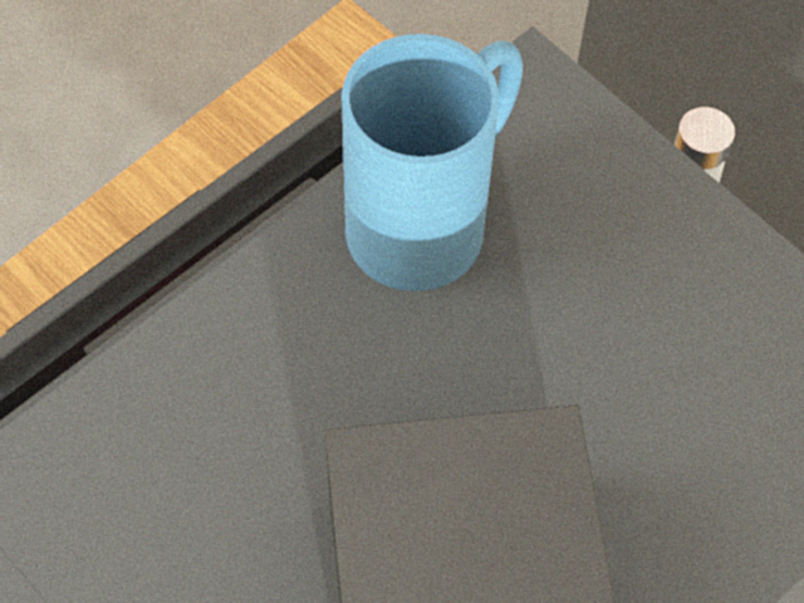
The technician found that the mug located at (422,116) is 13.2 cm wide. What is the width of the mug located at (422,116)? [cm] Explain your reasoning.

Actual size ≈ 13.2 cm (from the question)
No estimate is needed, so the answer is 13.2 cm.
